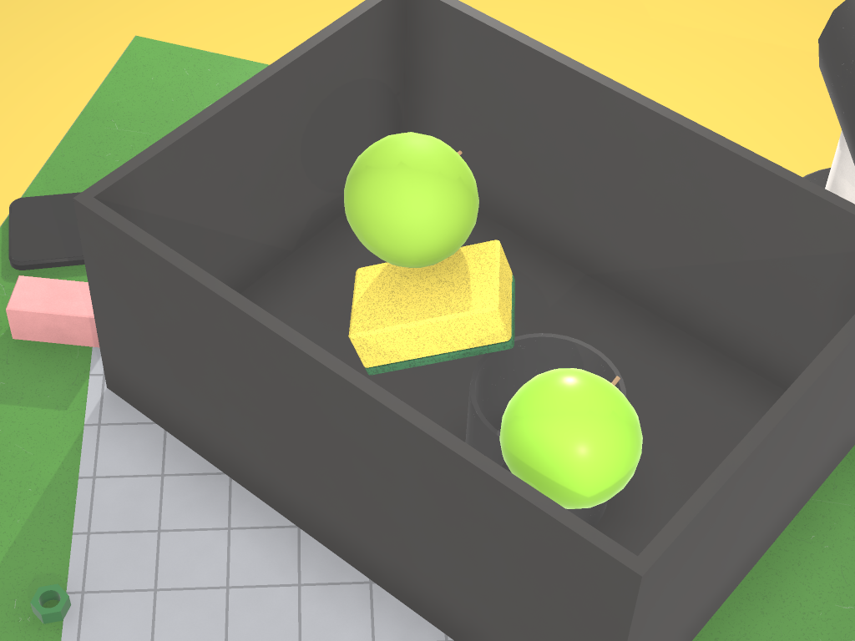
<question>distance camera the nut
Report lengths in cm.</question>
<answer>94.2 cm.</answer>
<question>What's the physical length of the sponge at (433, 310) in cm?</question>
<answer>10.2 cm.</answer>
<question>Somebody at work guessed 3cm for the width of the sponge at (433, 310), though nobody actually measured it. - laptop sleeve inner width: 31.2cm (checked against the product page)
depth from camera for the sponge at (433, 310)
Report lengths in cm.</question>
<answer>94.8 cm.</answer>
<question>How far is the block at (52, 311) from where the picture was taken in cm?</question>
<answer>106 cm.</answer>
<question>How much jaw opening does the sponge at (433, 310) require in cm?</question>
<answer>5.8 cm.</answer>
